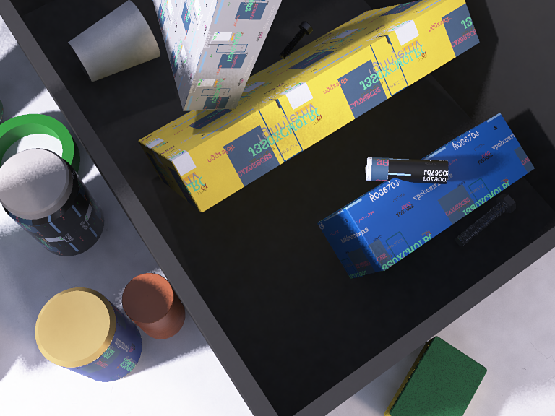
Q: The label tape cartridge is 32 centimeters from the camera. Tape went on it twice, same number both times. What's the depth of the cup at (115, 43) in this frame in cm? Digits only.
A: 67.9
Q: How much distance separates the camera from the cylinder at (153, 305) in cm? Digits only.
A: 55.3
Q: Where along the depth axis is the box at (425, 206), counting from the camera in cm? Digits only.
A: 54.6
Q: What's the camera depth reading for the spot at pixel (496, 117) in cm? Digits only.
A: 58.8
